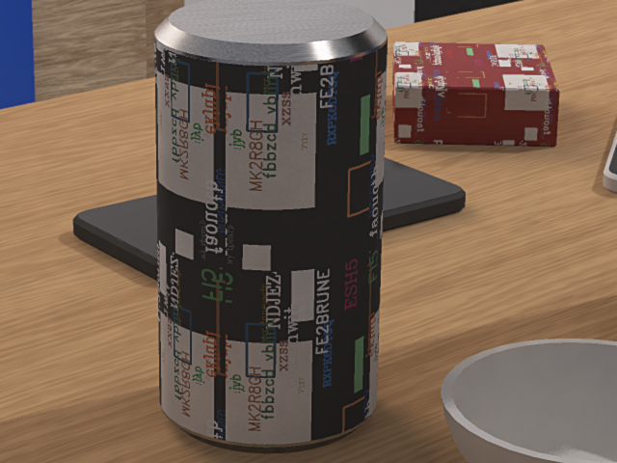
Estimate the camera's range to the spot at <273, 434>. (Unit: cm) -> around 54.3 cm
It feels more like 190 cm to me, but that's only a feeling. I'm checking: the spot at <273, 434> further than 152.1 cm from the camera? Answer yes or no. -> no
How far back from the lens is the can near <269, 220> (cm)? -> around 52.1 cm
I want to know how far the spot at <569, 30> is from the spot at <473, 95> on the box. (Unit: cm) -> around 23 cm
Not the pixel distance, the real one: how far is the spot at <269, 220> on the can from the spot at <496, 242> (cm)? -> around 21.6 cm
